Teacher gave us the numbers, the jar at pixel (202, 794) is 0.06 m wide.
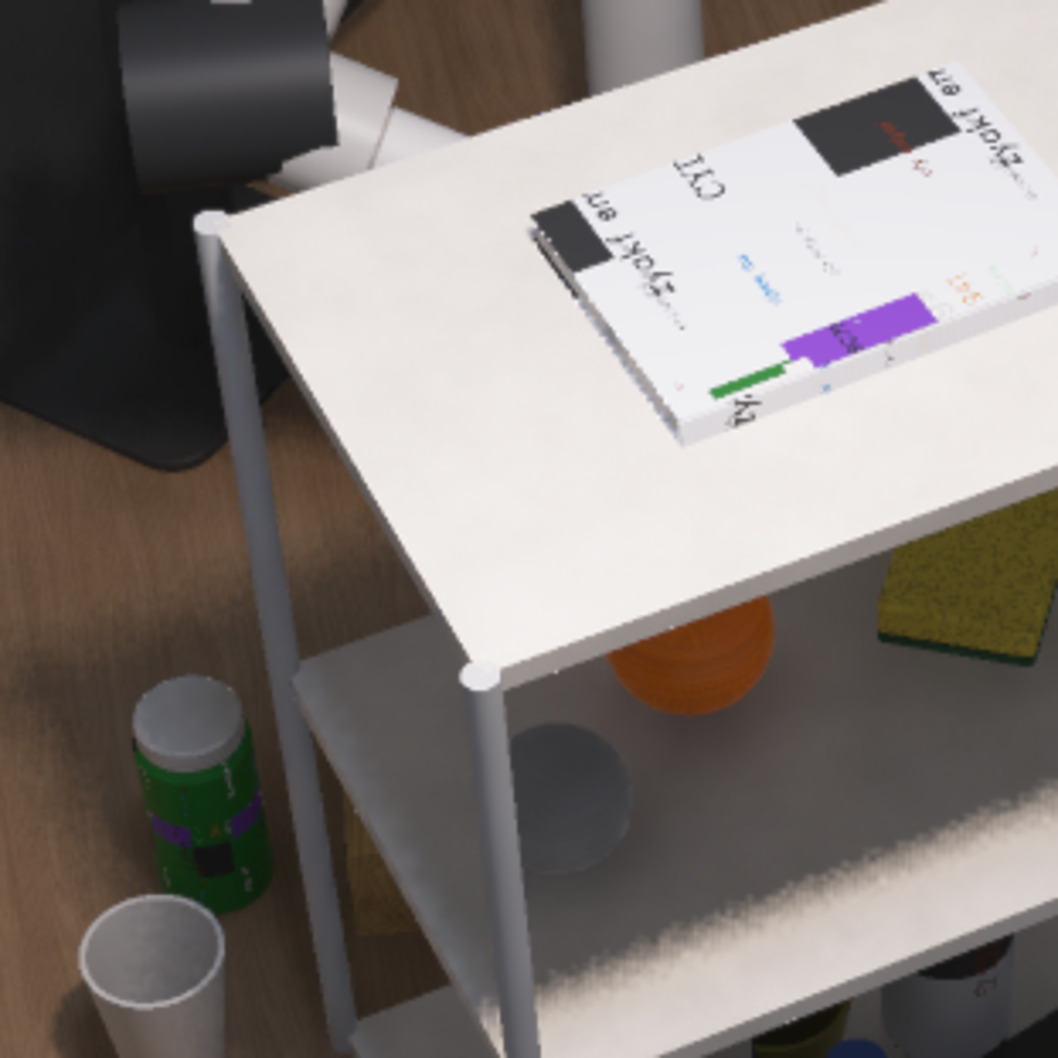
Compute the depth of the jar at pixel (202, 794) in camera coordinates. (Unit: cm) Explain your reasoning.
Actual size = 6.0 cm (from the question)
Opposite edges: (148, 806), (261, 783)
Size in pixels = sqrt((261 - 148)^2 + (806 - 783)^2) = 115 px
Focal length: about 4270 px
Depth = focal length * actual size / size in pixels = 4270 * 6.0 / 115 = 222.8 cm
